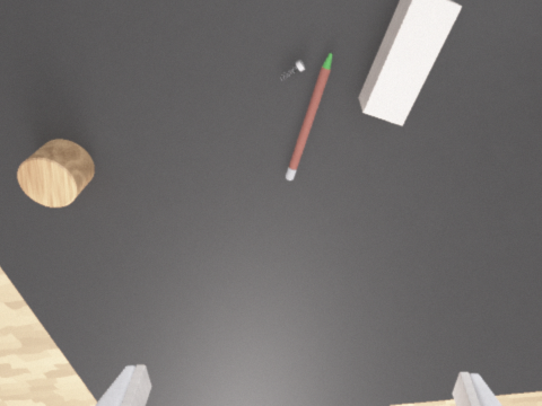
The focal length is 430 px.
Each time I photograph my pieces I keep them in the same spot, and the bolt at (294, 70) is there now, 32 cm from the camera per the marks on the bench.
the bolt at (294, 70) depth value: 32 cm
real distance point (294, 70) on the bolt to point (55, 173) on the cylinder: 19.9 cm
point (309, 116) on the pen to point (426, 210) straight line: 14 cm
